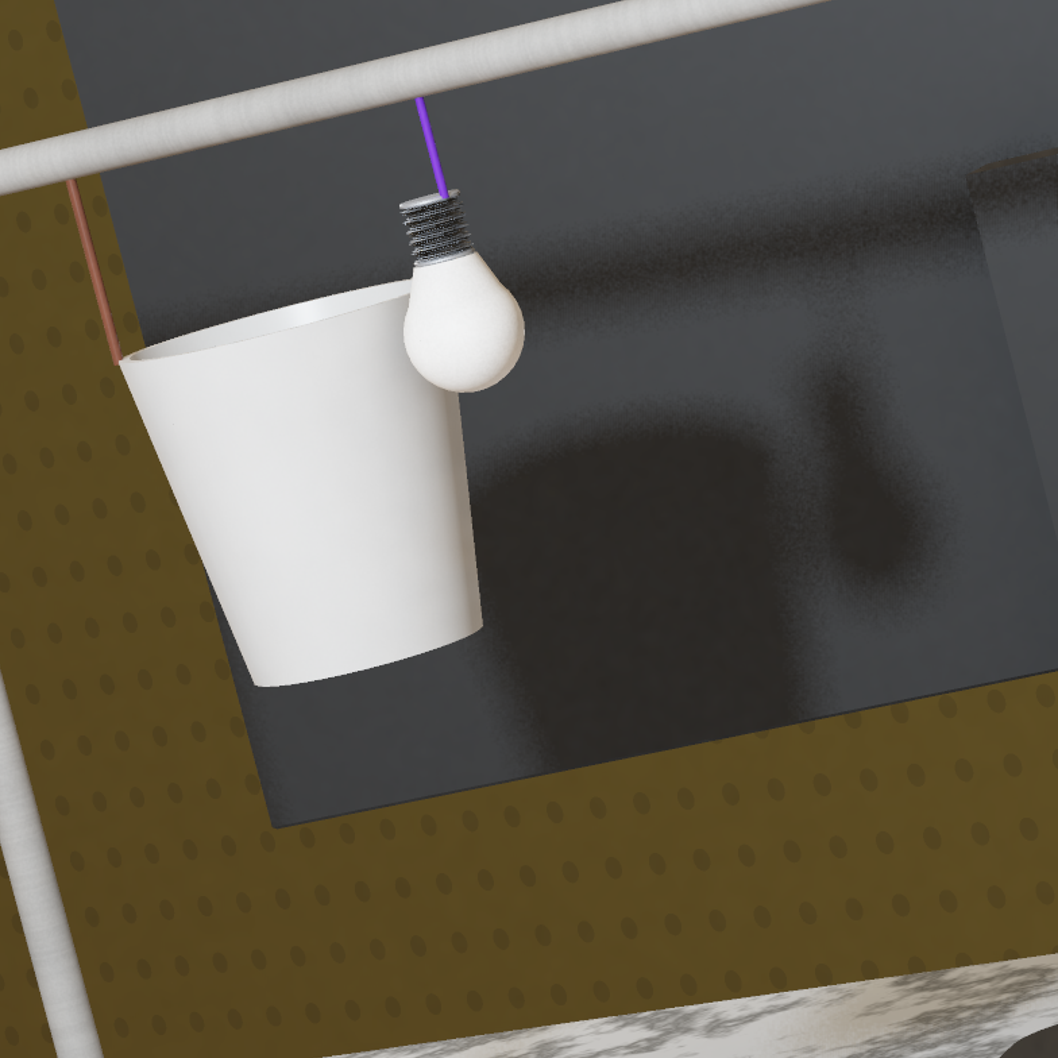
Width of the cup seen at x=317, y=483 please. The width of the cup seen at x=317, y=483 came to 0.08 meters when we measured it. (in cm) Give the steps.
True size ~ 8.0 cm (from the question)
So the width is 8.0 cm.
